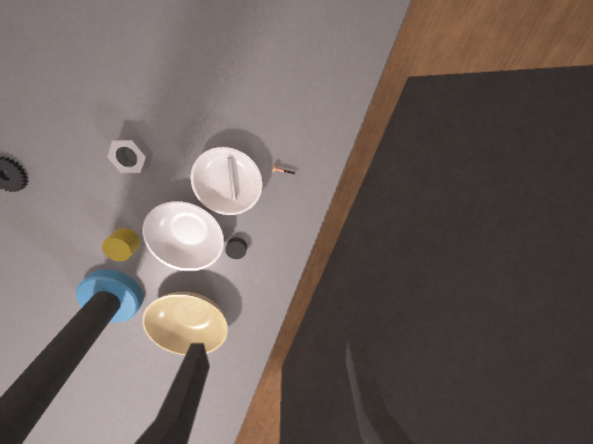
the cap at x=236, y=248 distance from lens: 39.4 centimeters.
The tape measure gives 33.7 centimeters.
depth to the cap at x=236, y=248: 33.7 centimeters.
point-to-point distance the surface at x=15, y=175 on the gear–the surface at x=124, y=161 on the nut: 12 centimeters.
